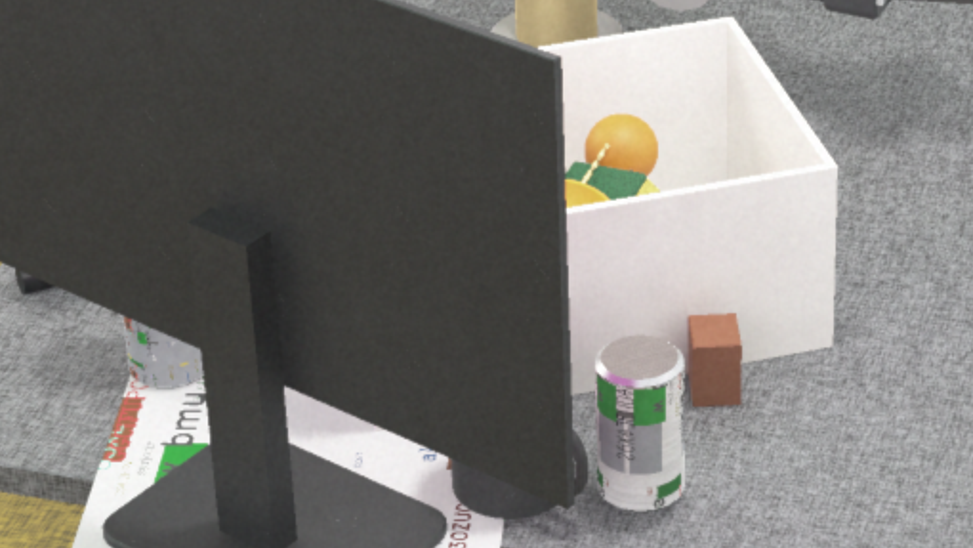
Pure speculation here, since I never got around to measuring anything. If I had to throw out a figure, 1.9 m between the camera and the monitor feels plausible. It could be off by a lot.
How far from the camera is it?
2.2 m

